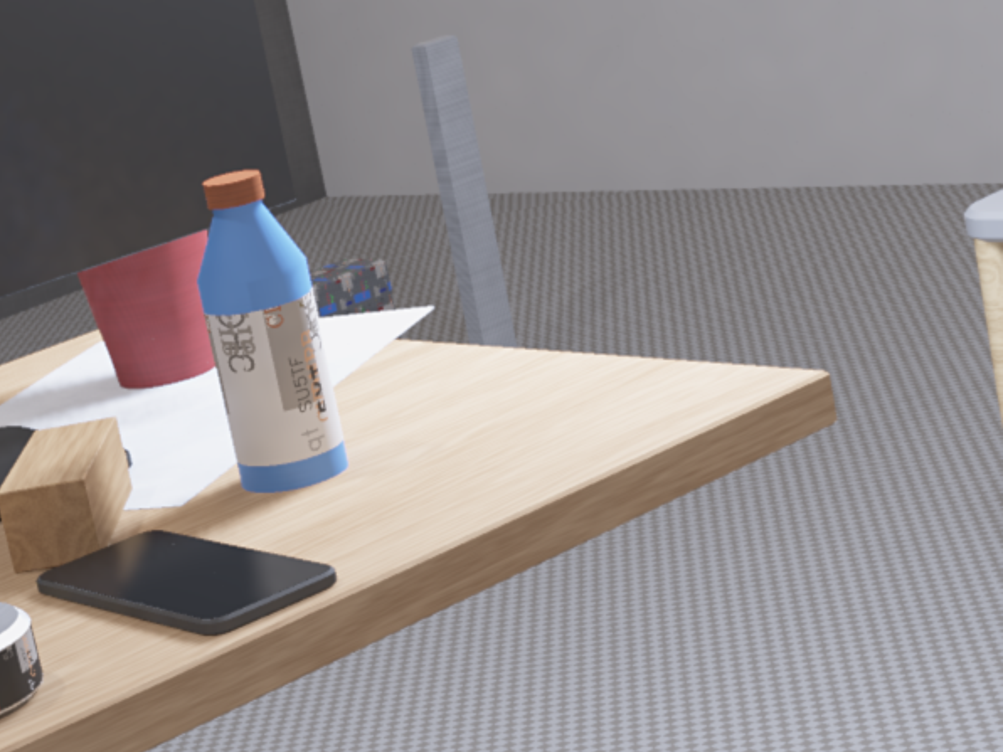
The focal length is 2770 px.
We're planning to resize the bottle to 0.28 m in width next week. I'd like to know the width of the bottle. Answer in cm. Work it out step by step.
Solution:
Depth ≈ 144.1 cm
Edges: (211, 342), (316, 320)
Apparent size = √((316 - 211)² + (342 - 320)²) = 107 px
Real size = depth × apparent size / focal length = 144.1 × 107 / 2770 = 5.6 cm
